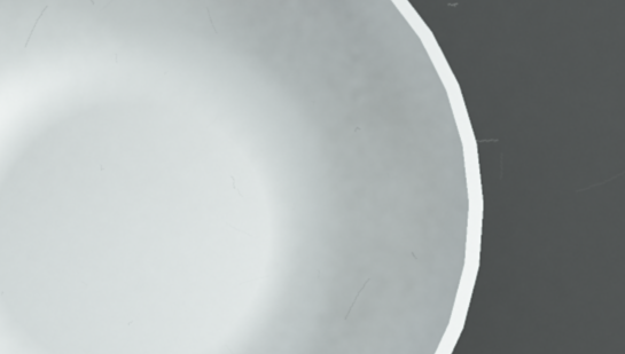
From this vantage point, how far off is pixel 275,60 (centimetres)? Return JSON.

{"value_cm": 34.5}

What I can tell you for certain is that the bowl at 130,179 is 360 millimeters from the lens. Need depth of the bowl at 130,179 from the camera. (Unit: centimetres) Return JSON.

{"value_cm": 36}

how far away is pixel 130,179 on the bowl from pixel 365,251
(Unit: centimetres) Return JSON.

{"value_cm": 6.4}

